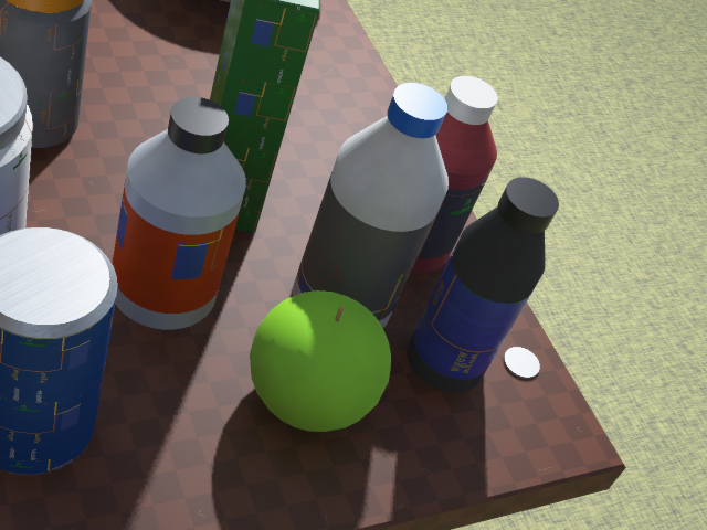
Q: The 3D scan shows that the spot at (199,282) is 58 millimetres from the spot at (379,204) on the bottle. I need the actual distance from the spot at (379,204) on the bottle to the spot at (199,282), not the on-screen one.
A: 58 millimetres
